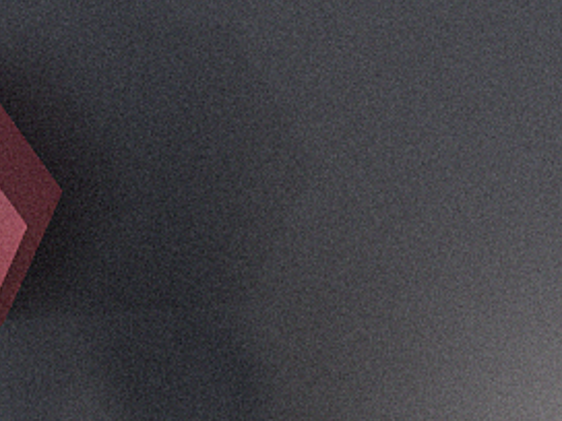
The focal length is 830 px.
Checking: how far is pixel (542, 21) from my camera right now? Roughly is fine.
10 cm
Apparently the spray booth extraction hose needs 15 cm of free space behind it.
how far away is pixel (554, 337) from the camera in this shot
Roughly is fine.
10 cm
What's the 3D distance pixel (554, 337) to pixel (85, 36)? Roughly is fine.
7 cm
